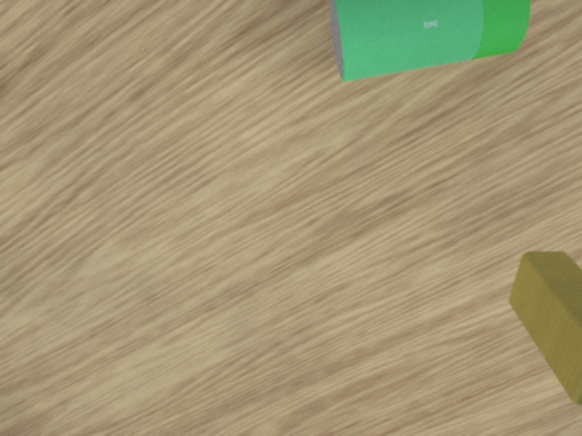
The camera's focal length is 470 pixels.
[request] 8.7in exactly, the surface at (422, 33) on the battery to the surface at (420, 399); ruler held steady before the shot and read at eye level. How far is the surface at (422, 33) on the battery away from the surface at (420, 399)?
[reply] 8.7in
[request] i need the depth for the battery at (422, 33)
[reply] approximately 6.1in
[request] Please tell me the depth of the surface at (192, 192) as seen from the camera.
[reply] approximately 8.5in
